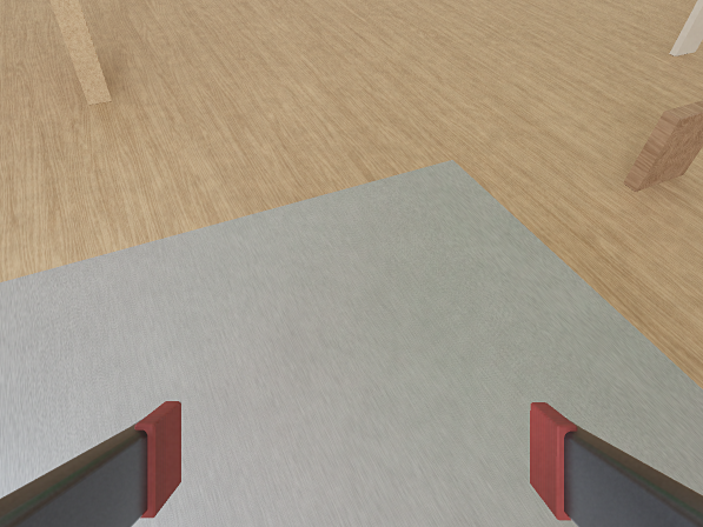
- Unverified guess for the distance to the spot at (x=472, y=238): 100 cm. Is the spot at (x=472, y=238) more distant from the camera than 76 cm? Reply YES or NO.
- NO
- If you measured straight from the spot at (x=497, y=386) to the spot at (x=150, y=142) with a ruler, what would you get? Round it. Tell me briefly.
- Roughly 171 cm.
